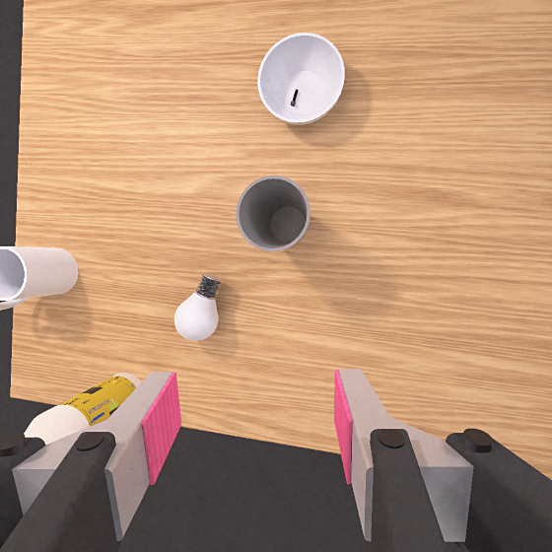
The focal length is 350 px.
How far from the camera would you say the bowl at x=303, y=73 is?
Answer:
Maybe 425 mm.
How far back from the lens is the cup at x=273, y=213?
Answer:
I'd estimate 437 mm.
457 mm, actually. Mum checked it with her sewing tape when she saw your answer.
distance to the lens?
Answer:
It's 457 mm.
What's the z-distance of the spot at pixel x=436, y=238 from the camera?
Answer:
It's 431 mm away.
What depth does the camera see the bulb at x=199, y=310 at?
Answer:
The camera is 436 mm from the bulb at x=199, y=310.
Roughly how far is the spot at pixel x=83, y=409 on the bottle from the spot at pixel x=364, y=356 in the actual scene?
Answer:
I get 342 mm.
